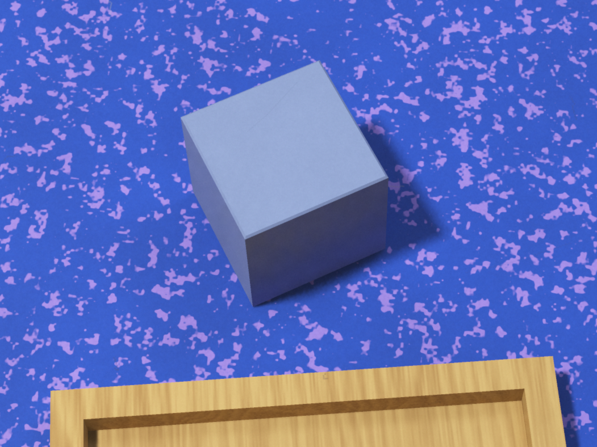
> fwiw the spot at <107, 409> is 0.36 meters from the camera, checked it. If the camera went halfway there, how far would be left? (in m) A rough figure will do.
0.18 meters
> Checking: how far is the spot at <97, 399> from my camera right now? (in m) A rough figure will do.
Around 0.36 meters
